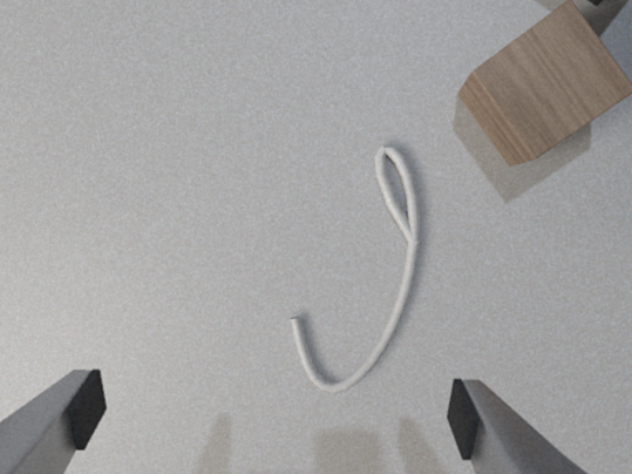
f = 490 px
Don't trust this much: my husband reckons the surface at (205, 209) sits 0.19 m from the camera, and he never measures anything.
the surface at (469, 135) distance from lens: 0.298 m
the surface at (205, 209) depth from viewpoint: 0.324 m
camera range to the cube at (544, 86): 0.241 m
